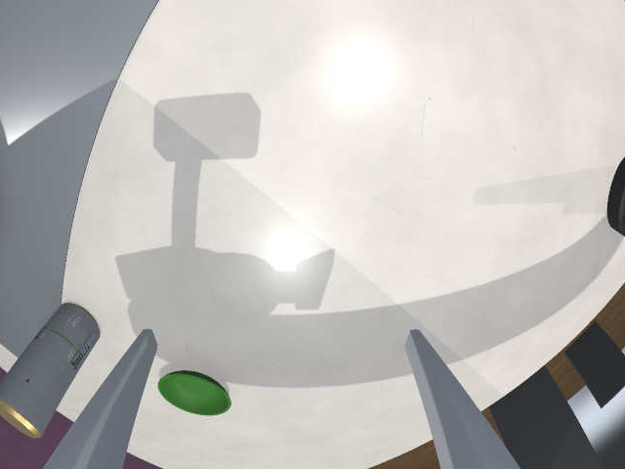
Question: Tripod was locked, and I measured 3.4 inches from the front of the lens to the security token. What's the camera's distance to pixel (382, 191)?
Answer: Approximately 7.6 inches.

